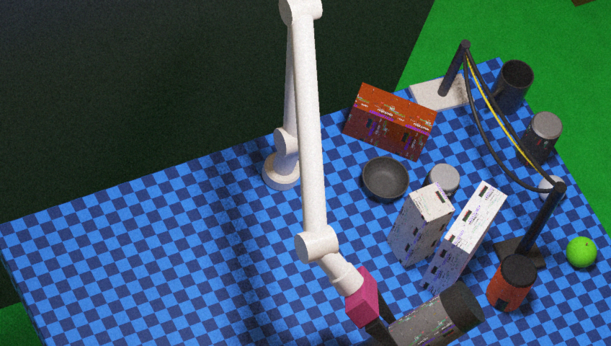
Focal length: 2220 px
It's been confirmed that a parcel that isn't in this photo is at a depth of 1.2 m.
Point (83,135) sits 4.61 m from the camera.
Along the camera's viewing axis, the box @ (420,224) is 4.21 m out.
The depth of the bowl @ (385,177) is 4.44 m.
